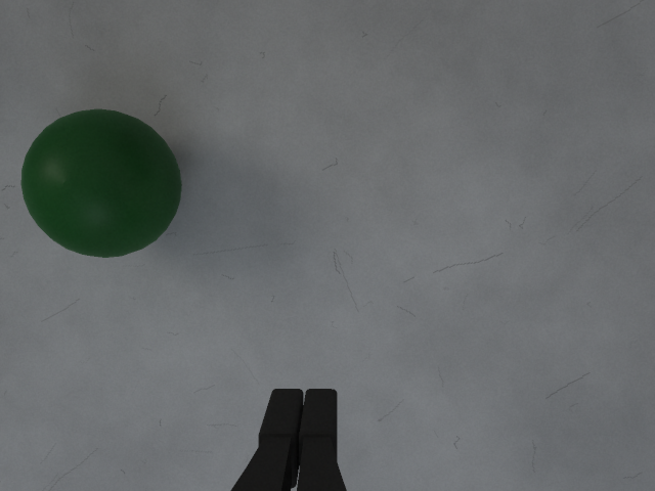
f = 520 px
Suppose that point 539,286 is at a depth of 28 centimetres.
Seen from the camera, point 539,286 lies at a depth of 28 centimetres.
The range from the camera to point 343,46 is 27 centimetres.
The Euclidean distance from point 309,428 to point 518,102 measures 20 centimetres.
